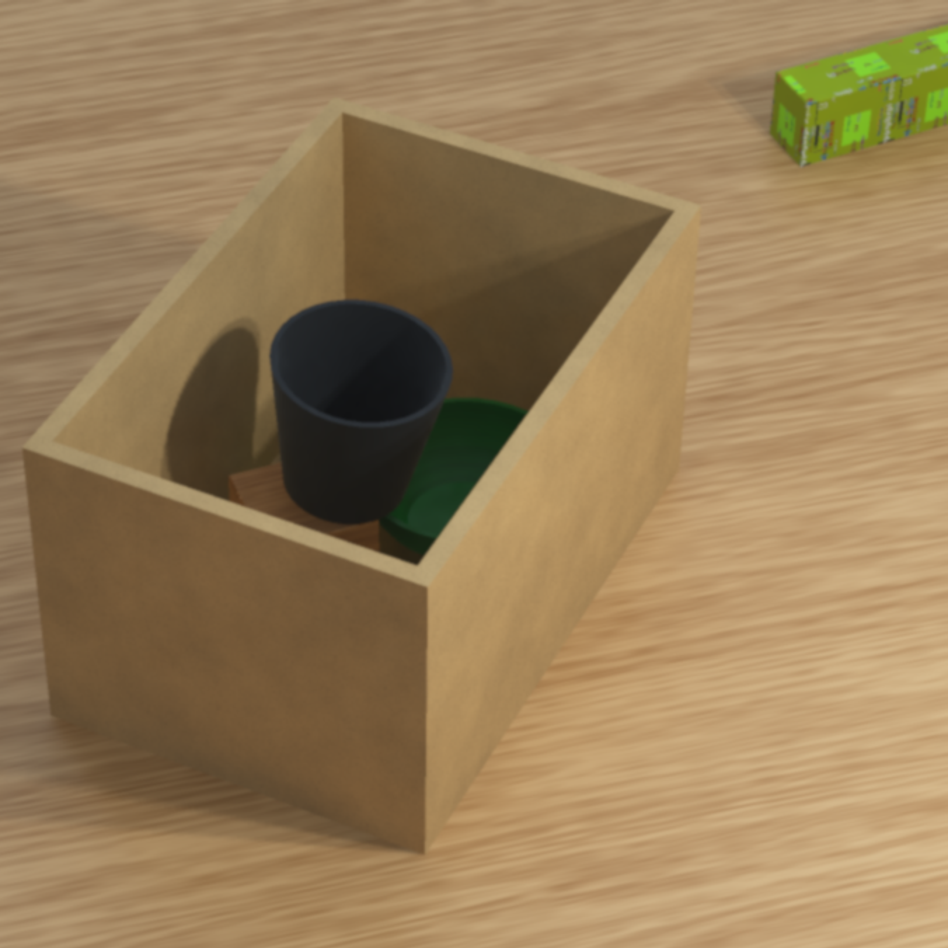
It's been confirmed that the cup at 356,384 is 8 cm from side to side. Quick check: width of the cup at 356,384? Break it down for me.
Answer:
Physical size = 8.0 cm (as stated)
Answer: 8.0 cm
